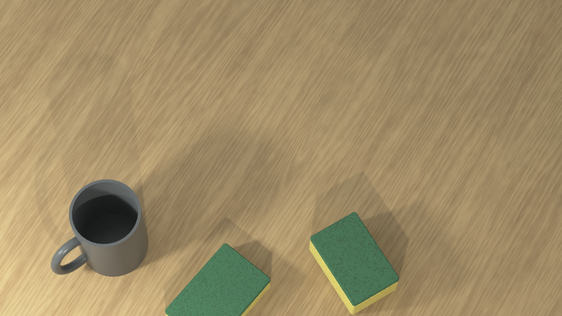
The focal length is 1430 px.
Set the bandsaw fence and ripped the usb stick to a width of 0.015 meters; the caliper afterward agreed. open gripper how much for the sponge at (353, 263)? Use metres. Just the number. 0.06
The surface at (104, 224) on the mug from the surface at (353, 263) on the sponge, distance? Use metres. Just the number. 0.27
